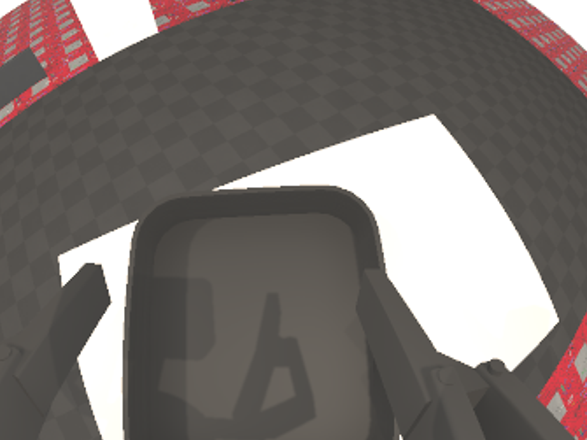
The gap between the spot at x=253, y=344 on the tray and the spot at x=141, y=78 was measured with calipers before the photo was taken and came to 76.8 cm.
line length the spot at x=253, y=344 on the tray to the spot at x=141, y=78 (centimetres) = 76.8
